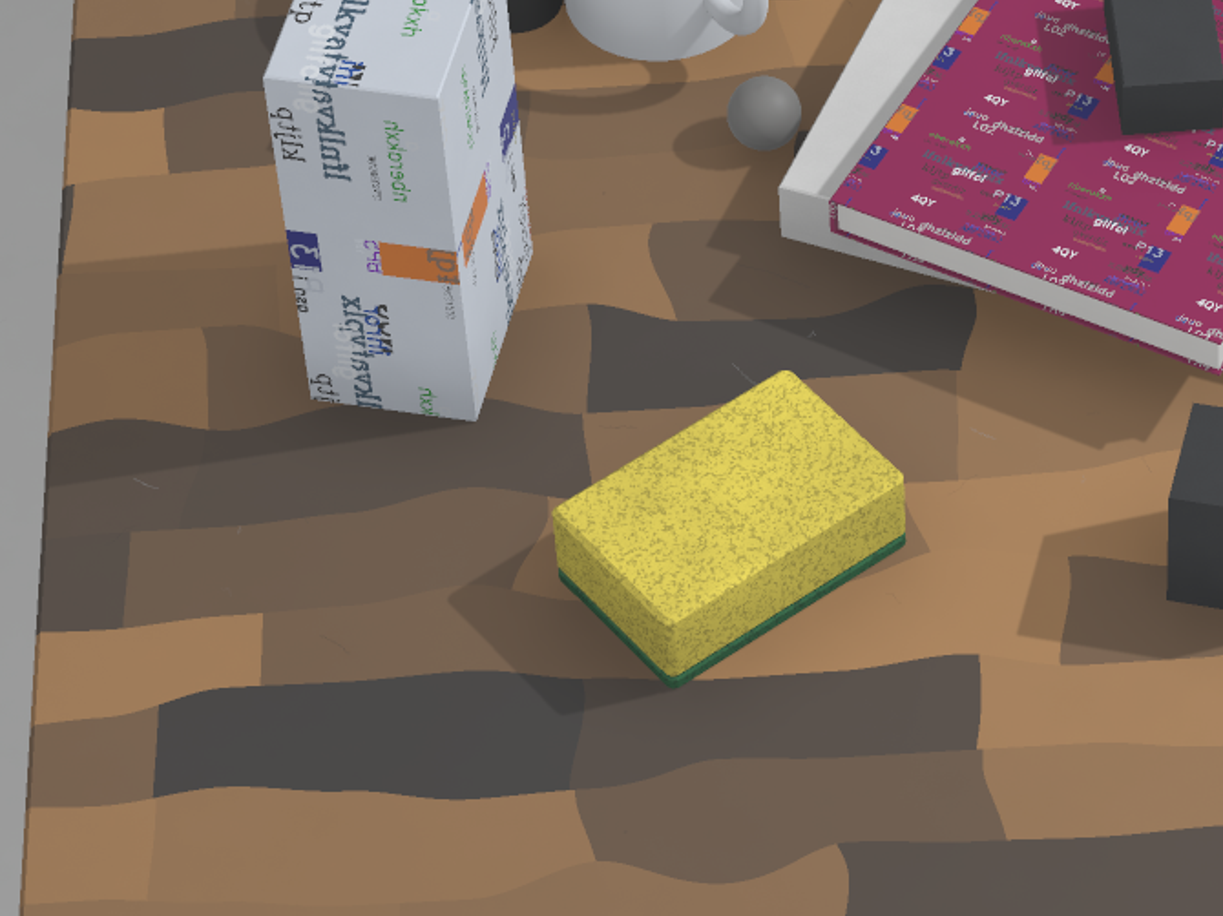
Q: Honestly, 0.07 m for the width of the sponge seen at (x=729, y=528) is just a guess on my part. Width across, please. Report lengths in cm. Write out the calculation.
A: Depth ≈ 197.1 cm
Edge pixels: (674, 435), (788, 618)
Size in the image = √((788 − 674)² + (618 − 435)²) = 216 px
Focal length ≈ 5520 px
Actual size = depth × size in the image / focal length = 197.1 × 216 / 5520 = 7.7 cm
